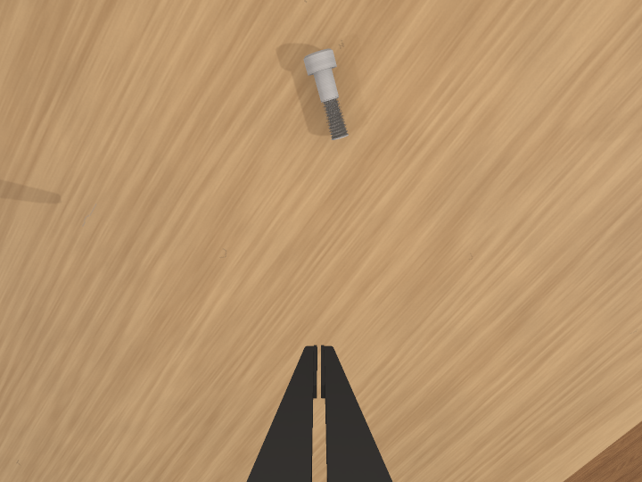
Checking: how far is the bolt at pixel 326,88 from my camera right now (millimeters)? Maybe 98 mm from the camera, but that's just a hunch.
approximately 165 mm
